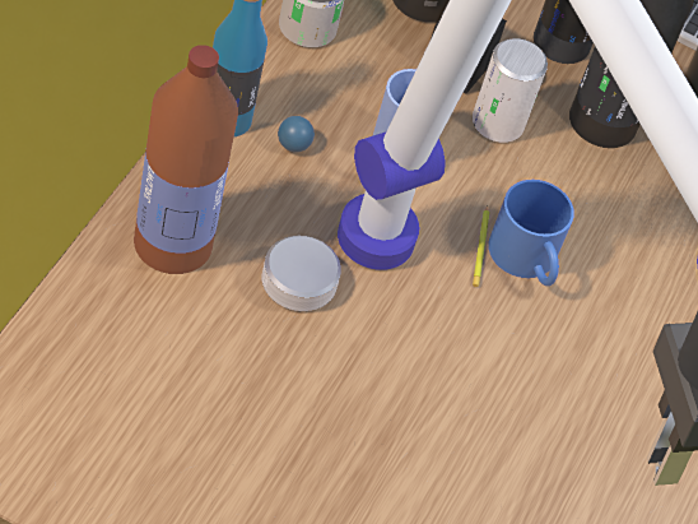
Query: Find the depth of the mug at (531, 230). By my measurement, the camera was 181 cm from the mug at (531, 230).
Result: 181 cm
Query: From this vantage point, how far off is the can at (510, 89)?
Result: about 181 cm
